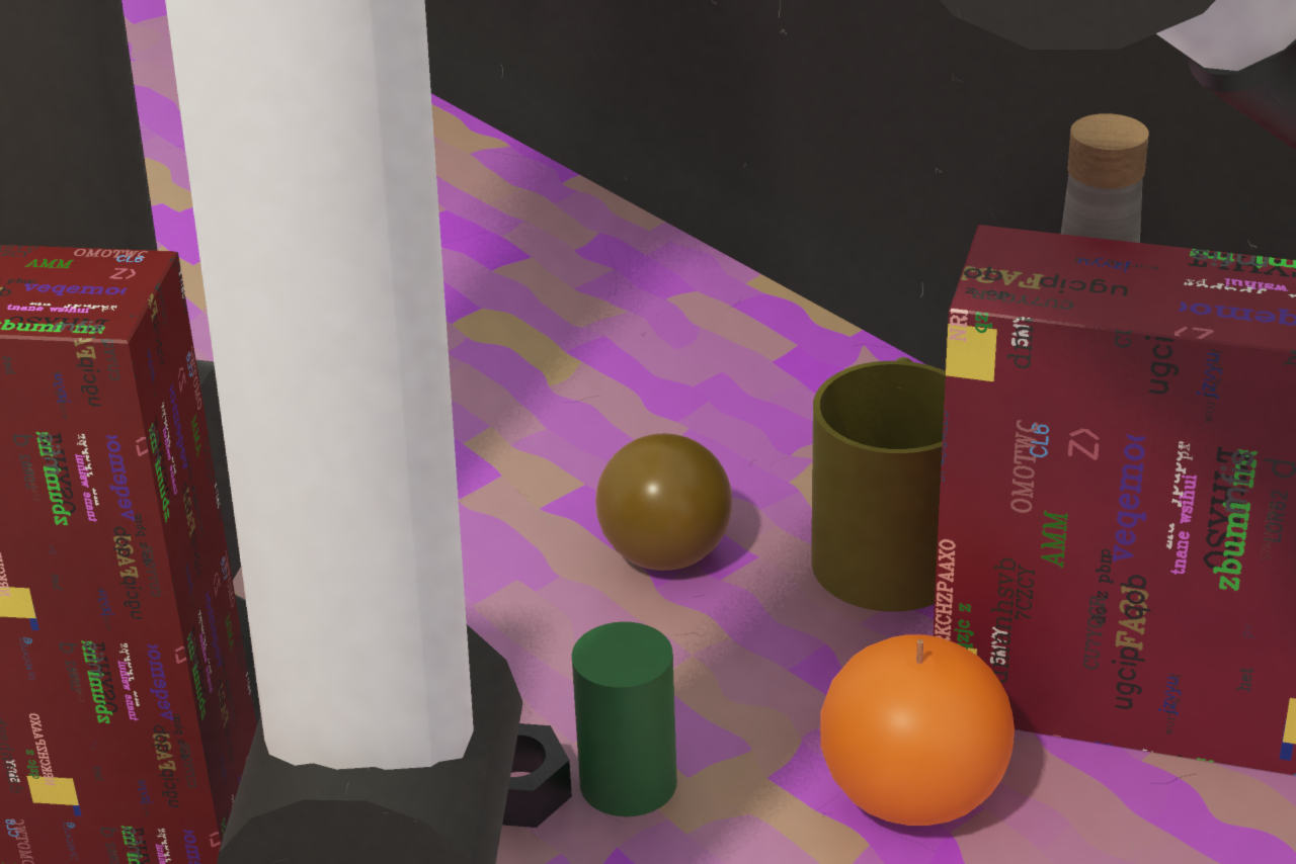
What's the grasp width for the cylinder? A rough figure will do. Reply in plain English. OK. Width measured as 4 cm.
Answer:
The physical width of the cylinder comes out to 4 cm.
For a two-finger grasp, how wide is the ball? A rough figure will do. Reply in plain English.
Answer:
The width across the ball works out to 6 cm.
